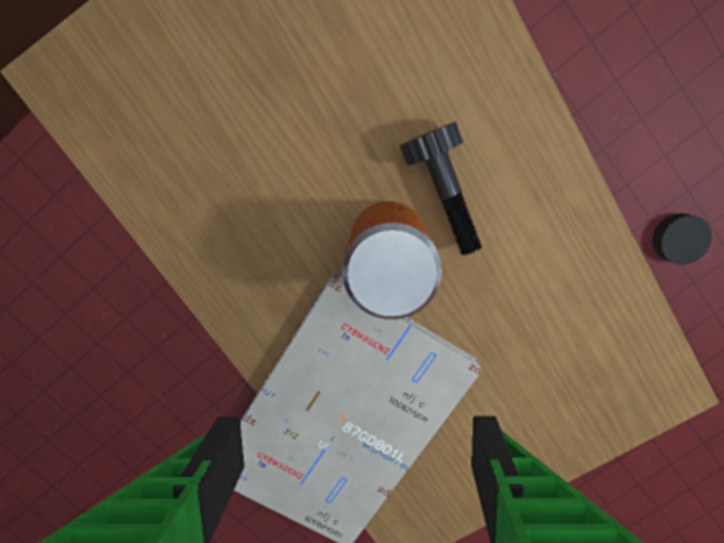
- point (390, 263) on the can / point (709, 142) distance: 31 cm
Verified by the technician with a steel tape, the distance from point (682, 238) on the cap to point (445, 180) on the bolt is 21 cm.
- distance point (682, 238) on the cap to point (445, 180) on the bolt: 21 cm
